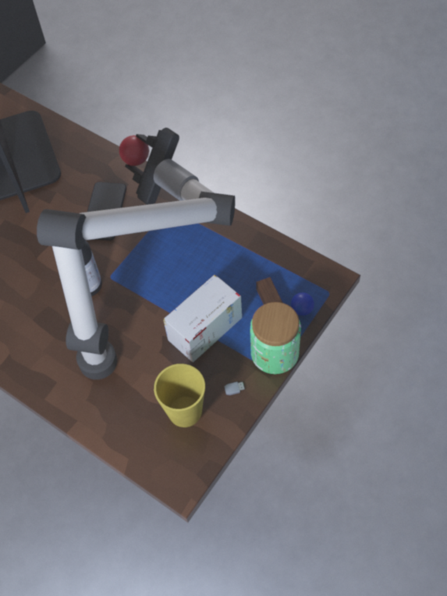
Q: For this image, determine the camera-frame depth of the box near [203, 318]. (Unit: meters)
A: around 1.4 metres
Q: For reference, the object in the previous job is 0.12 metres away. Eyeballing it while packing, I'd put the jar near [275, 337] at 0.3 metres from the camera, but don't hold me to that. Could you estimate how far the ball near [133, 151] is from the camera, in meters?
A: around 1.4 metres
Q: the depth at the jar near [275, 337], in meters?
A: around 1.3 metres
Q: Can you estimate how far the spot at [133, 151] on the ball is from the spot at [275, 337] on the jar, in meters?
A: around 0.4 metres
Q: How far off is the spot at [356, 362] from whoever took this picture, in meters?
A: around 2.1 metres
